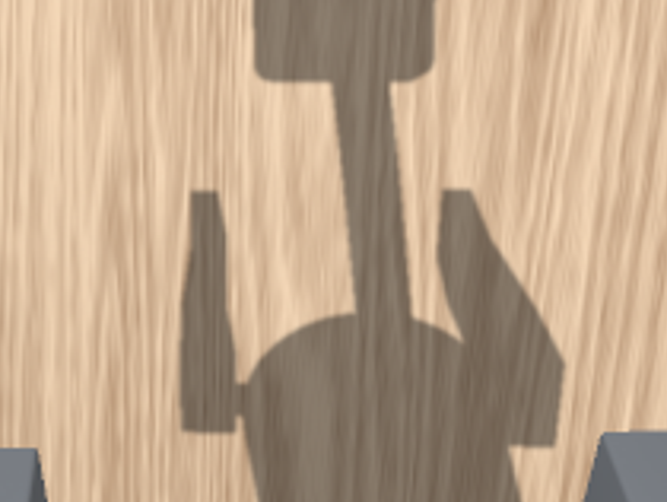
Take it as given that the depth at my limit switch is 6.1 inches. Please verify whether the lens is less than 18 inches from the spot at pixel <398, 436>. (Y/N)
Y

